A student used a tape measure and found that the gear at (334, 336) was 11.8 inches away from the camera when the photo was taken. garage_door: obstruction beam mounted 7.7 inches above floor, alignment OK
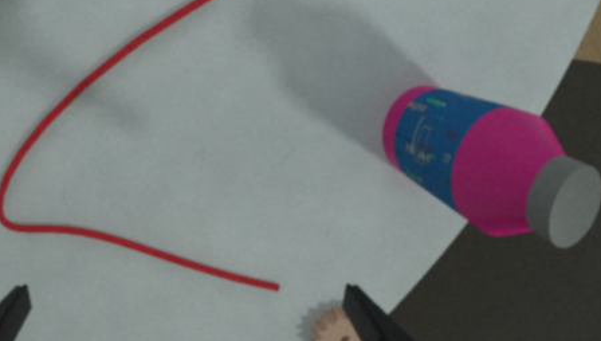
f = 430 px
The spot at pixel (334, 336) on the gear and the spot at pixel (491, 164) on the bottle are 7 inches apart.
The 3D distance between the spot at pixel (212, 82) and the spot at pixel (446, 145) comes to 5.2 inches.
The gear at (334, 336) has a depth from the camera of 11.8 inches.
